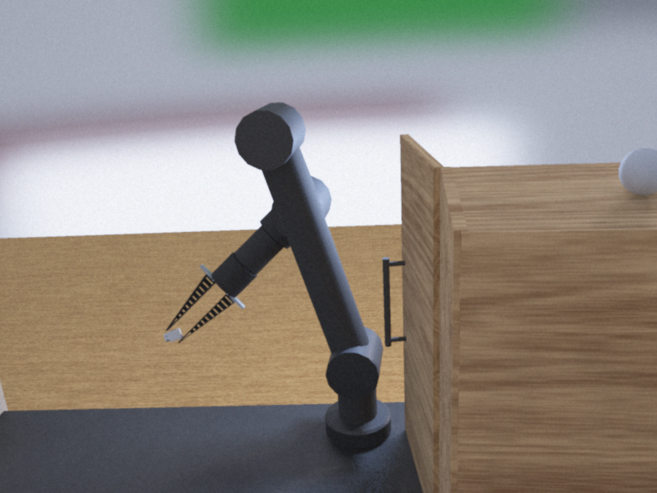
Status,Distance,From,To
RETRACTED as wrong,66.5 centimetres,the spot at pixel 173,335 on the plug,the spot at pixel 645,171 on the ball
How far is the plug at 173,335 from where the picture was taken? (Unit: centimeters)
About 111.5 centimetres
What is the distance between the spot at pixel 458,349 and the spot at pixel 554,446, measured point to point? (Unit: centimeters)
About 12.7 centimetres
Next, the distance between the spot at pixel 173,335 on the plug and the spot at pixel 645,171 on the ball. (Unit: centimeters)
About 82.6 centimetres
